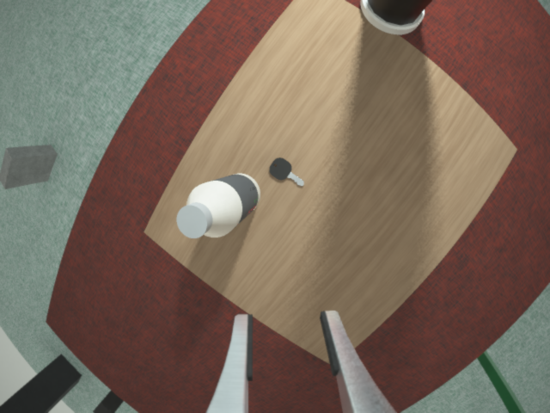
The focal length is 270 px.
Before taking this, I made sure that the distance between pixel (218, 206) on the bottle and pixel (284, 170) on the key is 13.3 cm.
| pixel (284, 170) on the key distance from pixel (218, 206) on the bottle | 13.3 cm |
